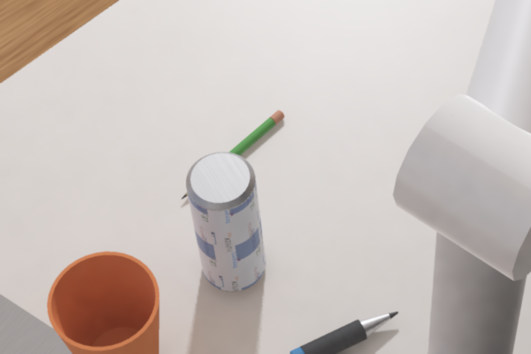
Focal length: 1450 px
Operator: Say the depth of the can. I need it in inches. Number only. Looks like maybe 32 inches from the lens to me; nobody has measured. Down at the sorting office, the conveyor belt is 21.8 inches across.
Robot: 43.3
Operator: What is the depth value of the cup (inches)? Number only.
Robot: 45.3
